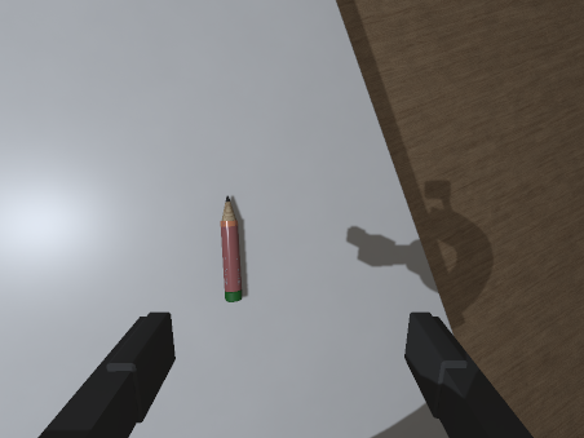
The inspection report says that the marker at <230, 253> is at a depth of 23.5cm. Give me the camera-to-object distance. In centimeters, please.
23.5 cm
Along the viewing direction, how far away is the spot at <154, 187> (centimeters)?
23.5 cm
